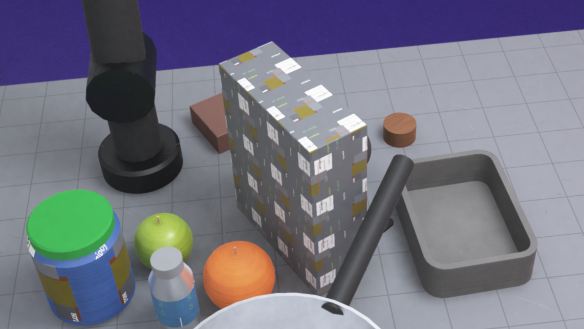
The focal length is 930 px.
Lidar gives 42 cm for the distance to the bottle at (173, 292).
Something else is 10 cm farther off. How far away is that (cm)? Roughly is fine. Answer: It works out to 52 cm.
